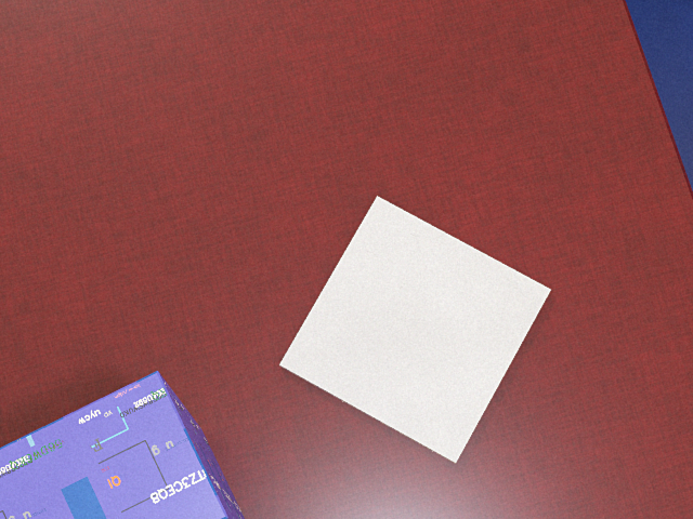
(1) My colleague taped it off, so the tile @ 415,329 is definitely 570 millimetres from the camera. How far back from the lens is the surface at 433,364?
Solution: about 567 millimetres
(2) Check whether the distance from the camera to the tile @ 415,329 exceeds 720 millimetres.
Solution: no
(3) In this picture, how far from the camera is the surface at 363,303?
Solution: about 572 millimetres
